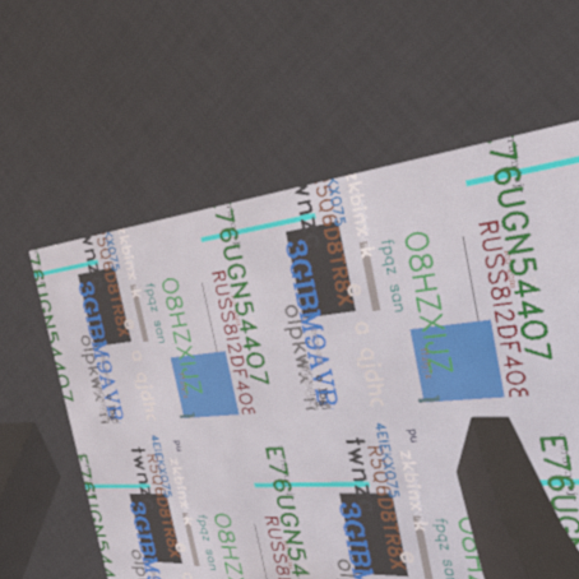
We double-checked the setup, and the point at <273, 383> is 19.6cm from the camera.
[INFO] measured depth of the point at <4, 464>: 8cm
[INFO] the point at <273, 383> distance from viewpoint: 19.6cm
